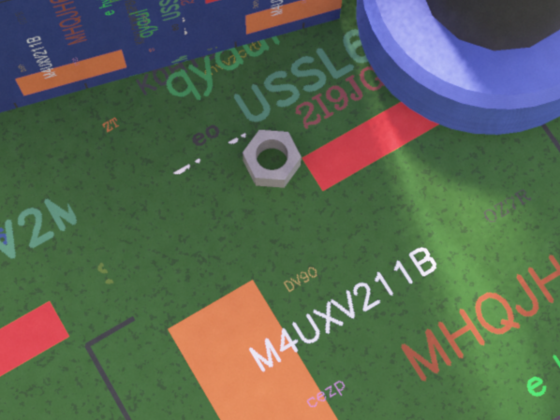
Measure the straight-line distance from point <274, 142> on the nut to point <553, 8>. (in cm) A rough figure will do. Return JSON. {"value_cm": 12}
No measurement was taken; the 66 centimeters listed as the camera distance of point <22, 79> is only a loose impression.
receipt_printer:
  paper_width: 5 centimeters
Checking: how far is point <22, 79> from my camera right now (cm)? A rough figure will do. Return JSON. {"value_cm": 45}
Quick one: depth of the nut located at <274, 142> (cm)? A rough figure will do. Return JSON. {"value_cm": 46}
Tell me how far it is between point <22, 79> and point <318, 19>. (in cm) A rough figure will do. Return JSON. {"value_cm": 12}
